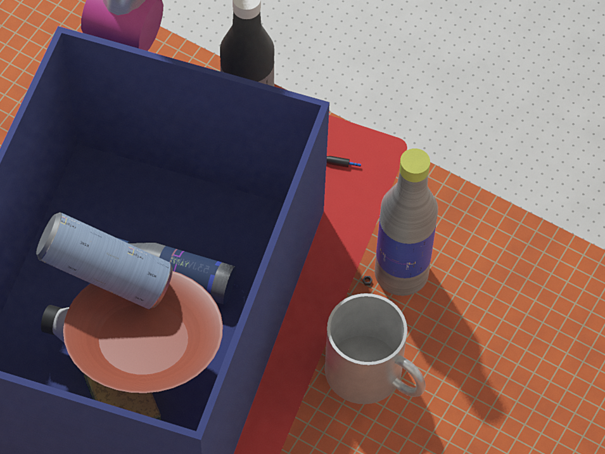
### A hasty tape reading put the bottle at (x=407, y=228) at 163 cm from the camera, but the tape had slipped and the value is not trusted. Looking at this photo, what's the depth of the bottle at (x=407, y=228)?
Approximately 213 cm.

